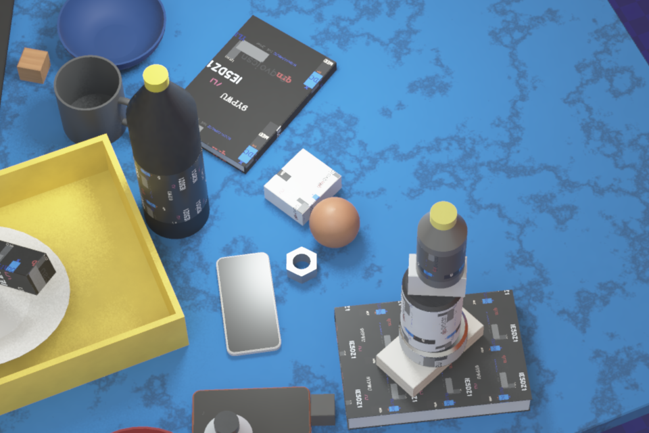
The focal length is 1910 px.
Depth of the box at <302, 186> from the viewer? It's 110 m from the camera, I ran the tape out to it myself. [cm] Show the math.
110 m can't be right, so I'll go by the picture.
Actual span ≈ 8.5 cm
Endpoints: (280, 208), (324, 164)
Apparent span = √((324 − 280)² + (208 − 164)²) = 62 px
Distance = focal length × actual span ÷ apparent span = 1910 × 8.5 ÷ 62 = 261.9 cm
